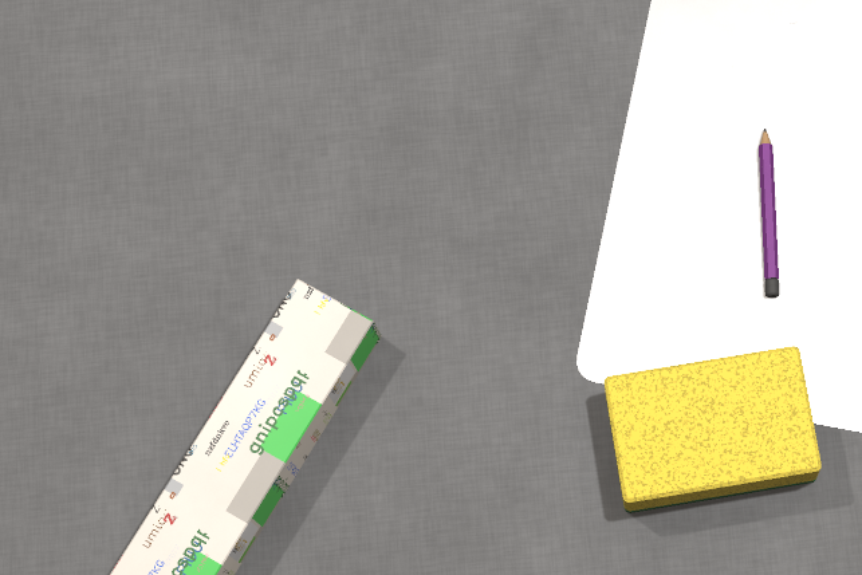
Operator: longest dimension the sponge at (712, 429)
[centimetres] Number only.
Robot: 10.8
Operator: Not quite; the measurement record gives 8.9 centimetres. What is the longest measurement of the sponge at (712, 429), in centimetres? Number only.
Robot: 8.9
